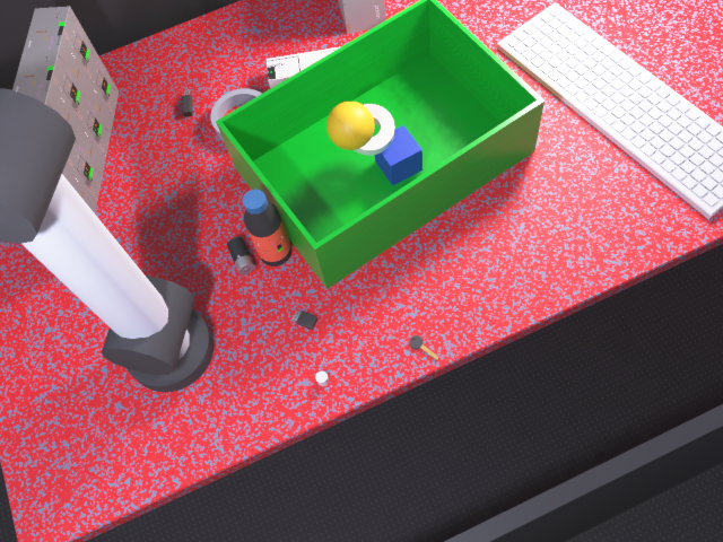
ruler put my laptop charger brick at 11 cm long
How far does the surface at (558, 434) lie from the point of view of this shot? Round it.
About 162 cm.
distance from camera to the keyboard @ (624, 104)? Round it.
About 115 cm.
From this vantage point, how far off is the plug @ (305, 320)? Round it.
About 105 cm.
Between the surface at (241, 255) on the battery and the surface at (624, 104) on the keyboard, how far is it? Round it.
About 62 cm.
